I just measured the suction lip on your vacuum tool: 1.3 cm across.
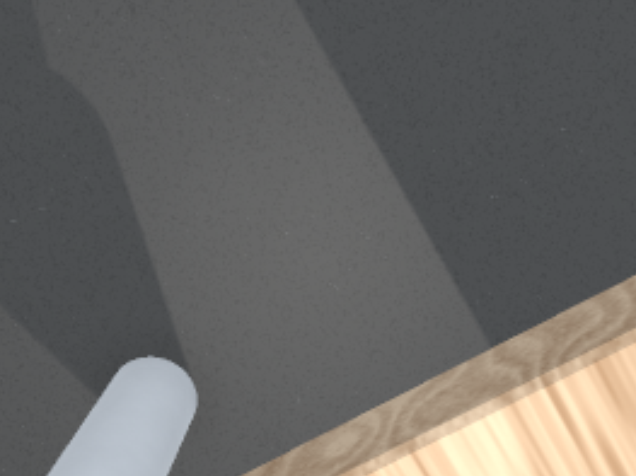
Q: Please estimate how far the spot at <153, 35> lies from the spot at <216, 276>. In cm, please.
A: ~23.1 centimeters
